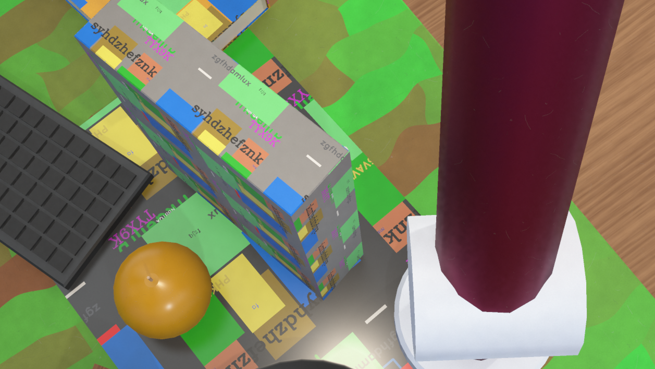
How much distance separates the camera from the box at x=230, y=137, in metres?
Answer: 0.556 m
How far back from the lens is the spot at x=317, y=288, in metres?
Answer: 0.746 m
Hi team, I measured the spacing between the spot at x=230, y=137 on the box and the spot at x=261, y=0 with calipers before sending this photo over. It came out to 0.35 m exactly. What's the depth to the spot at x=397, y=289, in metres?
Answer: 0.763 m
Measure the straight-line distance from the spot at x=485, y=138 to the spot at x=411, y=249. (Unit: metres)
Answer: 0.172 m
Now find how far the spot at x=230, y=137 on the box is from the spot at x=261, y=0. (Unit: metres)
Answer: 0.35 m
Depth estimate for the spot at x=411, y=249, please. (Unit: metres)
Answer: 0.606 m
